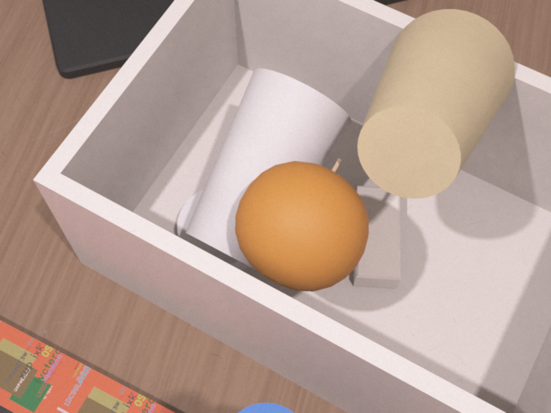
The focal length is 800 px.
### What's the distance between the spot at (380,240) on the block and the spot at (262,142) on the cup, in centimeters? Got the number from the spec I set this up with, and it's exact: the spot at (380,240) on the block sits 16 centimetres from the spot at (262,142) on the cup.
Based on your figure, 16 centimetres.

